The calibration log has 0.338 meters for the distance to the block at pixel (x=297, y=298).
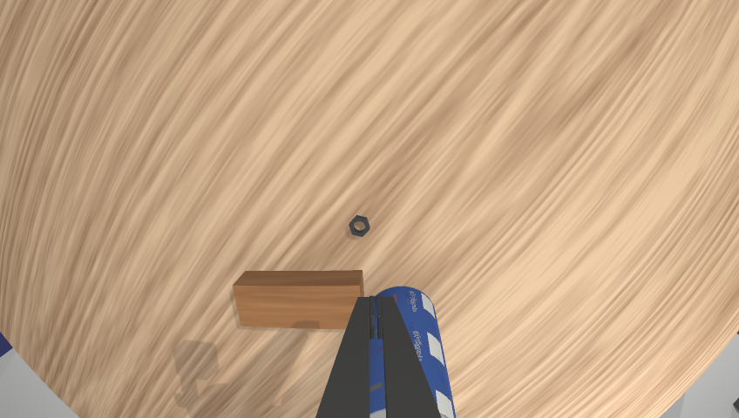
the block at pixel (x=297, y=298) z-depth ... 0.338 meters
